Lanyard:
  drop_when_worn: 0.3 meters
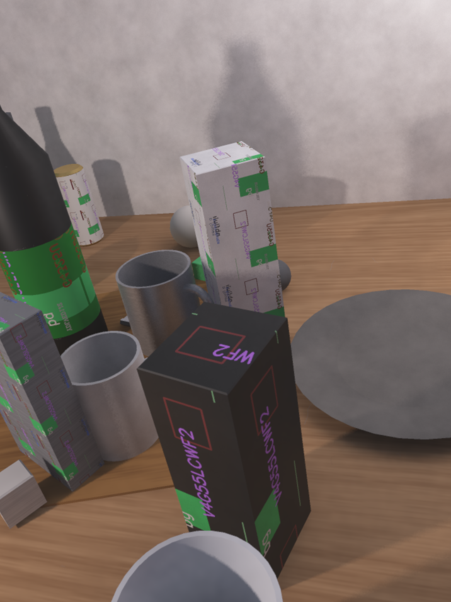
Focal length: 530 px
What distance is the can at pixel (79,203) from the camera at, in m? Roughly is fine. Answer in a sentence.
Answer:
The can at pixel (79,203) sits about 0.88 meters away.
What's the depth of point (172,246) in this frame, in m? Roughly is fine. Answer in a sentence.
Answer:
It's roughly 0.87 meters from the lens.
